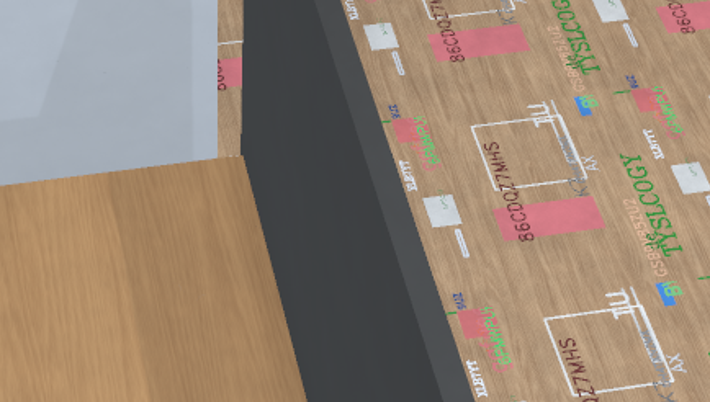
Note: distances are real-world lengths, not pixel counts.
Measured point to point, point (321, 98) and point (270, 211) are 0.35 metres apart.
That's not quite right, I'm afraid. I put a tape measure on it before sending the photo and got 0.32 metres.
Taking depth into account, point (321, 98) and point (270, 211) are 0.32 metres apart.
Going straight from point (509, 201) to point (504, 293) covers 0.16 metres.
